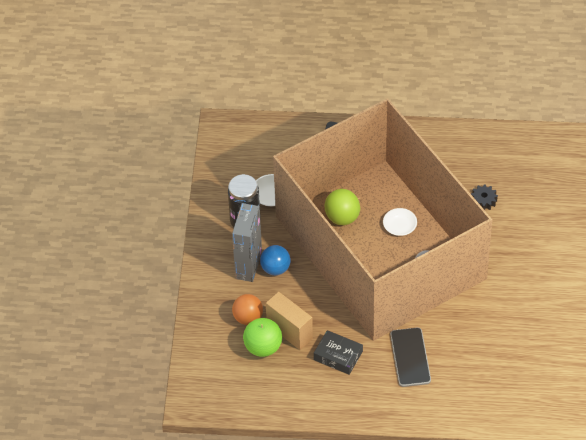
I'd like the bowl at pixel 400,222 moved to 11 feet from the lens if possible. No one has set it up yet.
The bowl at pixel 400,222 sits 15 feet from the camera.
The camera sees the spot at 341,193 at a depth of 15 feet.
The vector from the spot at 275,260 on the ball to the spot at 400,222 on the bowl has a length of 1 foot.
